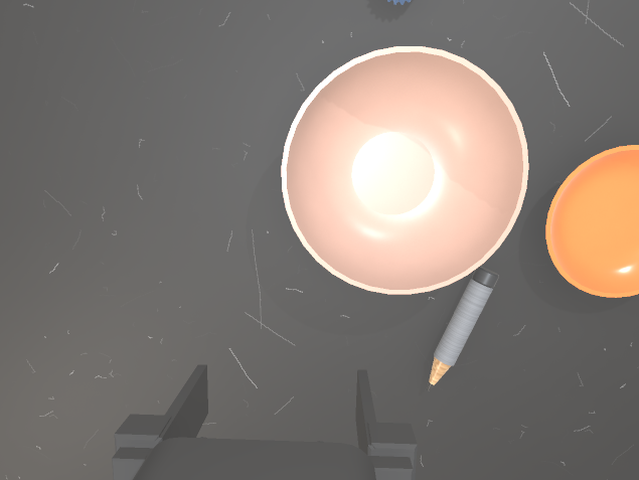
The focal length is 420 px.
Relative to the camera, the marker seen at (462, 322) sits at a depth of 0.29 meters.
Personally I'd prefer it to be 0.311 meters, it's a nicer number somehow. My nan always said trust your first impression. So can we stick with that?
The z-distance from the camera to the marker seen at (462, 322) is 0.29 meters.
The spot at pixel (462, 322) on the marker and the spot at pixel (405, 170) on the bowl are 0.113 meters apart.
